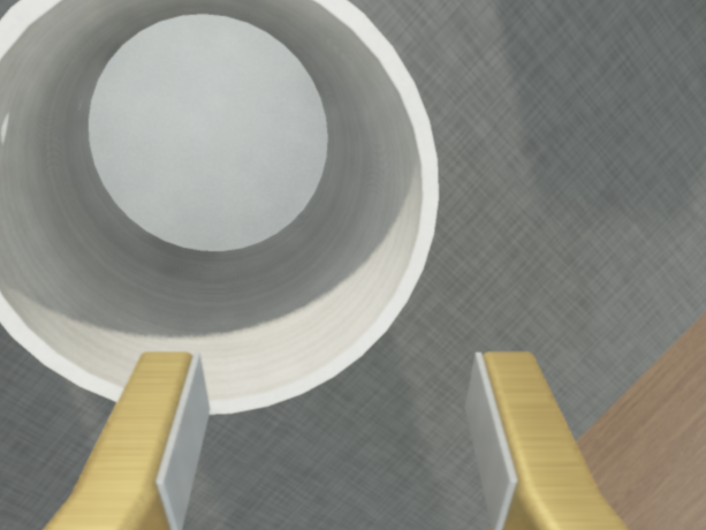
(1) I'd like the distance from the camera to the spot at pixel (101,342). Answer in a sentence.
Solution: The range from the camera to the spot at pixel (101,342) is 11.7 cm.
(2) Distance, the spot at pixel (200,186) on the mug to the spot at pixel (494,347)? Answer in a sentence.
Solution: In the real scene, the spot at pixel (200,186) on the mug and the spot at pixel (494,347) are separated by 13.8 cm, point to point.
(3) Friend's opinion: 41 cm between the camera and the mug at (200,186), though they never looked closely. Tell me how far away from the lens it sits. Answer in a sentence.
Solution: Relative to the camera, the mug at (200,186) sits at a depth of 19.4 cm.
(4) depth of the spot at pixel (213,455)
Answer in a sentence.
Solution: The spot at pixel (213,455) sits 23.3 cm from the camera.
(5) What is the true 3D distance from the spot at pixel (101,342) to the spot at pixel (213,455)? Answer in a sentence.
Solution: A straight line from the spot at pixel (101,342) to the spot at pixel (213,455) would be 13.2 cm long.
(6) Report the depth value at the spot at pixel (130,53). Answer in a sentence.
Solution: Seen from the camera, the spot at pixel (130,53) lies at a depth of 17.7 cm.
